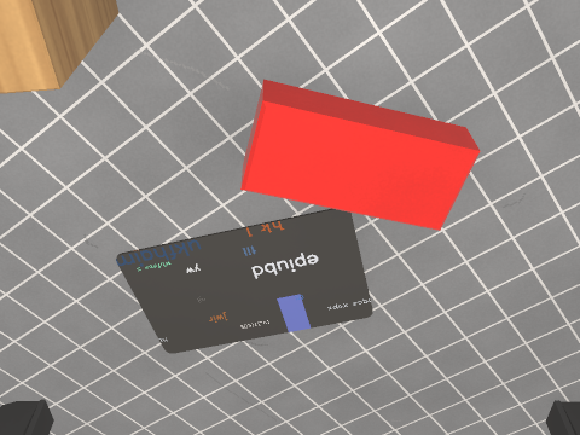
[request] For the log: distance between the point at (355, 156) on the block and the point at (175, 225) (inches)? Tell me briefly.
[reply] I'd say 3 inches.
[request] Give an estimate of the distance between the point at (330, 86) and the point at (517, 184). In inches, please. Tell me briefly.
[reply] Just about 3 inches.
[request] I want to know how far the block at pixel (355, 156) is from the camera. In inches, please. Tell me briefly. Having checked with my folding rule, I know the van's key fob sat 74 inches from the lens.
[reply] Maybe 6 inches.
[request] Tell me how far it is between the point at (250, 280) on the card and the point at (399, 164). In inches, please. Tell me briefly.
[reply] About 3 inches, straight-line.
